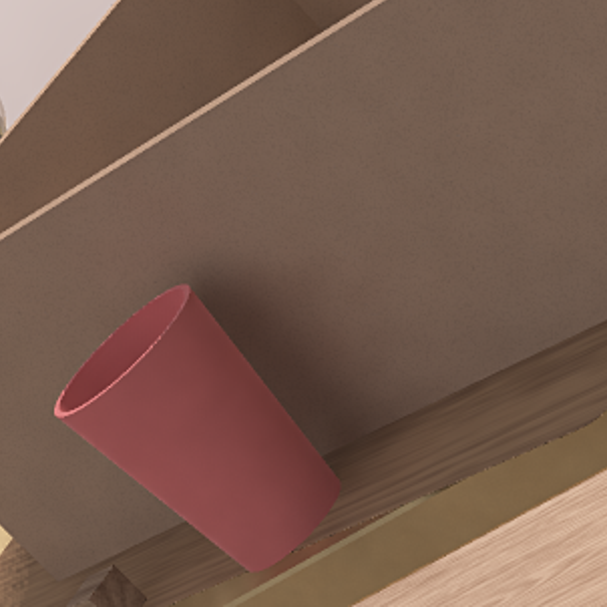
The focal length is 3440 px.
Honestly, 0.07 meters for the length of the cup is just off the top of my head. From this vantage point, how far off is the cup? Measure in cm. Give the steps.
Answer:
Physical span ≈ 13.2 cm
Edges: (108, 337), (307, 536)
Apparent span = √((307 − 108)² + (536 − 337)²) = 281 px
Distance from the camera = focal length × physical span / apparent span = 3440 × 13.2 / 281 = 161.6 cm
